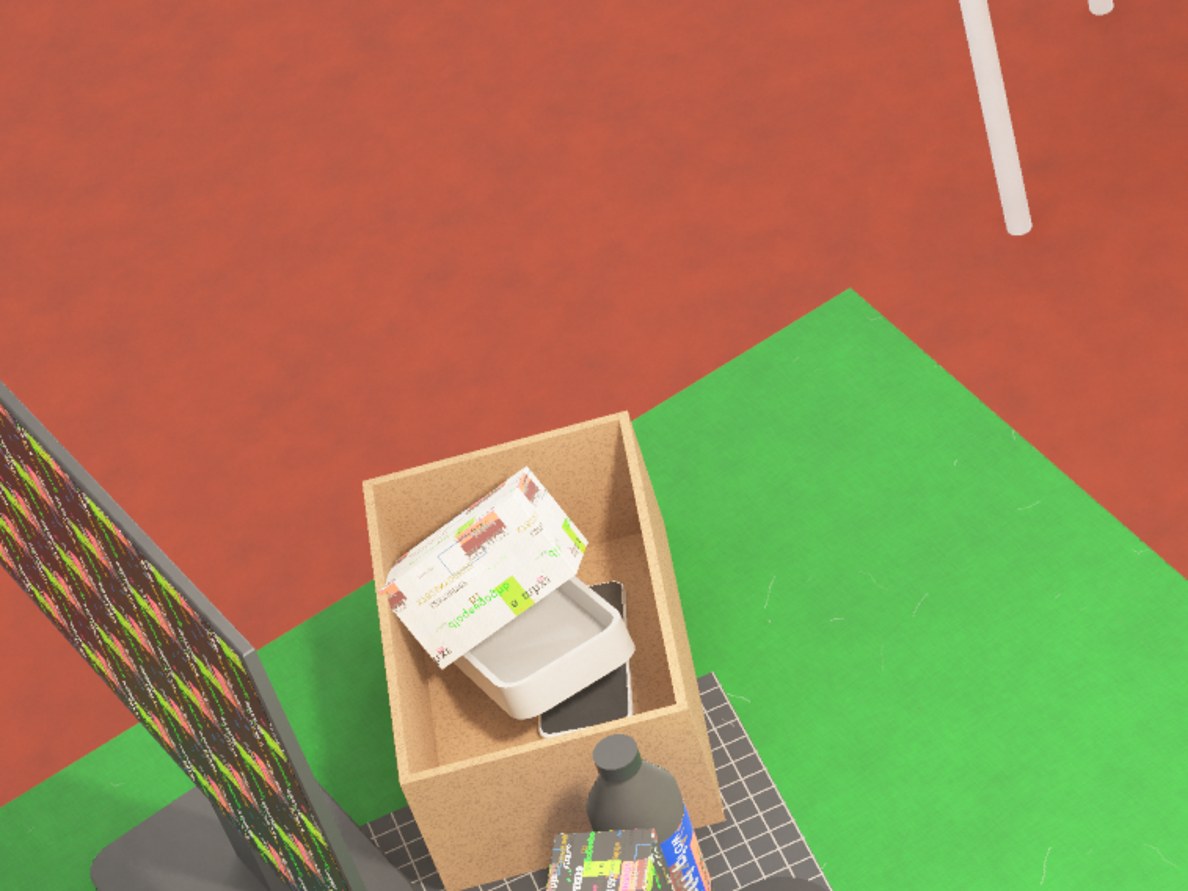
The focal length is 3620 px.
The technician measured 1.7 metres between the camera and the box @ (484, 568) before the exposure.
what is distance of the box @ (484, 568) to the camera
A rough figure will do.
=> The scene depth at the box @ (484, 568) is 1.7 metres.
